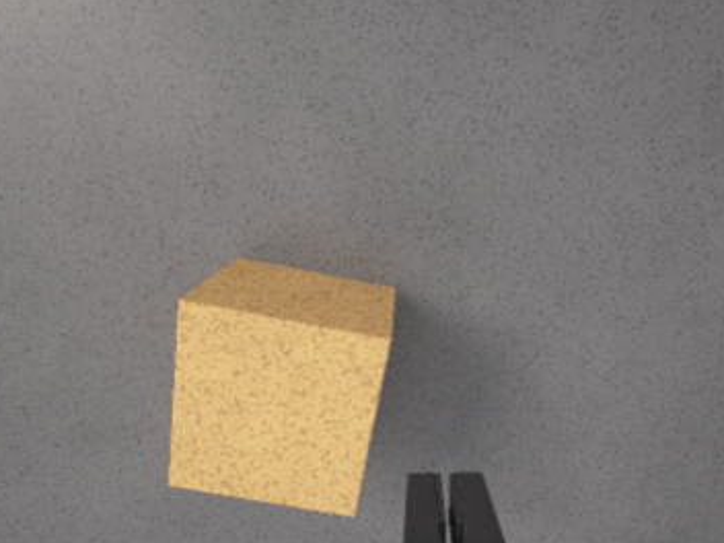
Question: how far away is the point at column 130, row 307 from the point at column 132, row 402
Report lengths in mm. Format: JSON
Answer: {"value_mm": 57}

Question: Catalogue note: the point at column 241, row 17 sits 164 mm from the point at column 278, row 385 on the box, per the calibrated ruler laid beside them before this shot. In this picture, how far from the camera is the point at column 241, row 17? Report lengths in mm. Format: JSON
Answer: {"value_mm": 267}

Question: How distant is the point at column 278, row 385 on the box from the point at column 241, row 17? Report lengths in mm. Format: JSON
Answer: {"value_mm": 164}

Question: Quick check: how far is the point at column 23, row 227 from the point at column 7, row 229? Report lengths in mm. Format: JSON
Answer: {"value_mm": 9}

